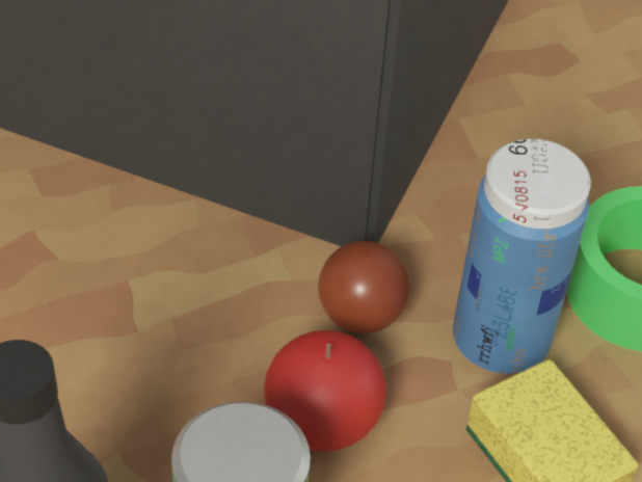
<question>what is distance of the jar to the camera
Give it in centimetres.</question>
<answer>80.2</answer>
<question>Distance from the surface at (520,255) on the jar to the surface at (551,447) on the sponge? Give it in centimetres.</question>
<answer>11.1</answer>
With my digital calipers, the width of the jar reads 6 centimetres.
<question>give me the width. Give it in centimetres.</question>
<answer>6</answer>
